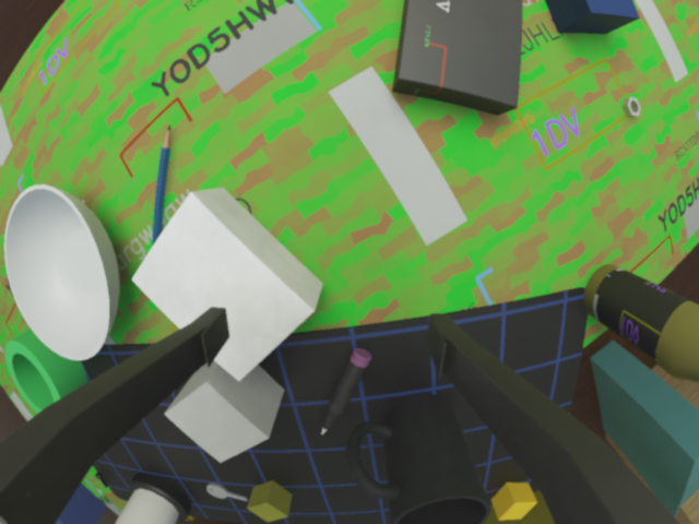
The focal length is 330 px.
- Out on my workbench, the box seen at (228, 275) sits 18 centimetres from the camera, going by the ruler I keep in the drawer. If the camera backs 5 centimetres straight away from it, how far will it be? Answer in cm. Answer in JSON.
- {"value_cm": 23}
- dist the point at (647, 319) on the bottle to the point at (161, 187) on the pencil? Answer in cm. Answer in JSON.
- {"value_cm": 35.4}
